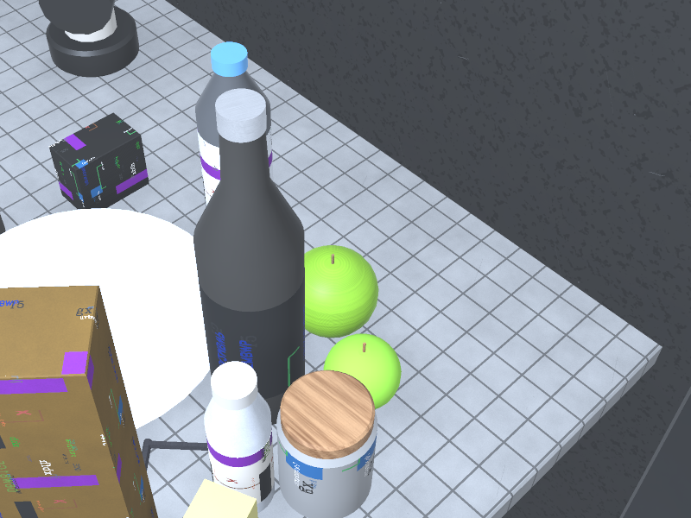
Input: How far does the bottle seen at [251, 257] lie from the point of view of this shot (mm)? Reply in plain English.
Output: Measured from the camera, the bottle seen at [251, 257] is 621 millimetres away.
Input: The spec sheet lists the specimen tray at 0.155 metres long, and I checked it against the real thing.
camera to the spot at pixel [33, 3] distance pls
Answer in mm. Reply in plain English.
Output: The range from the camera to the spot at pixel [33, 3] is 1145 millimetres.
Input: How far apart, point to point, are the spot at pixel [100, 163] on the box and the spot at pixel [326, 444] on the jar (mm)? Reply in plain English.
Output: Going straight from the spot at pixel [100, 163] on the box to the spot at pixel [326, 444] on the jar covers 387 millimetres.
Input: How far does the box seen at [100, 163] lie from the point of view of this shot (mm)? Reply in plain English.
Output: The box seen at [100, 163] has a depth from the camera of 881 millimetres.
